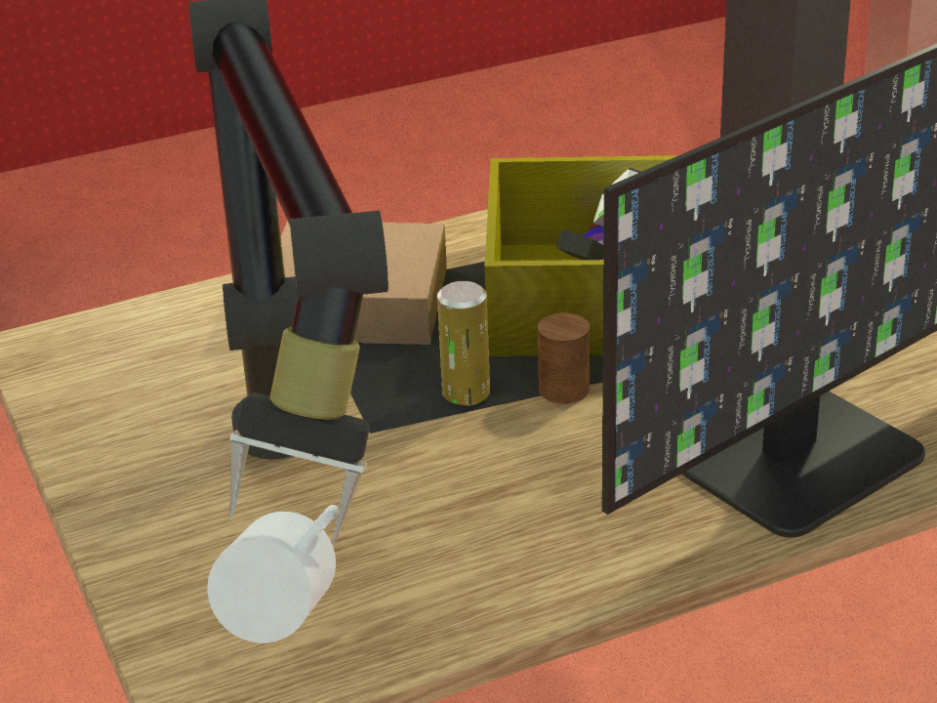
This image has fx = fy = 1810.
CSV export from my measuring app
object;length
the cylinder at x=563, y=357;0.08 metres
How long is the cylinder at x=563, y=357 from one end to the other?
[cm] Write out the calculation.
Physical size ≈ 8.0 cm (from the question)
So the length is 8.0 cm.
